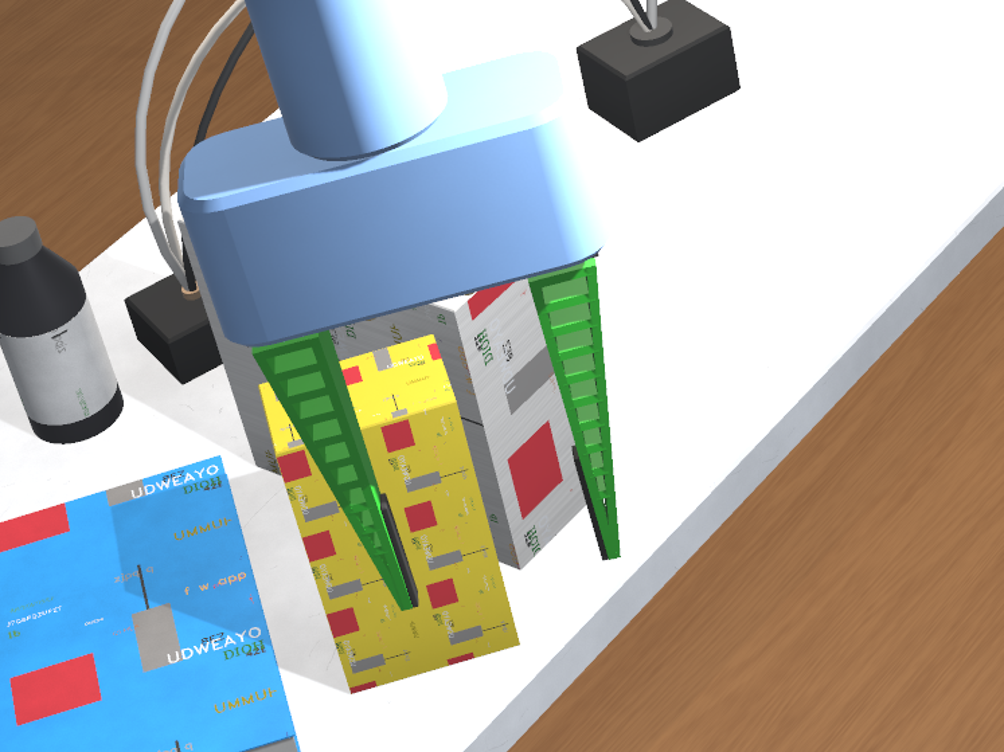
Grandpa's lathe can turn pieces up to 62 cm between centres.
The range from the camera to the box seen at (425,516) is 145 cm.
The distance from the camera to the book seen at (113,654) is 155 cm.
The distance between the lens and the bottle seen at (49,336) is 169 cm.
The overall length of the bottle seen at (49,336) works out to 14 cm.
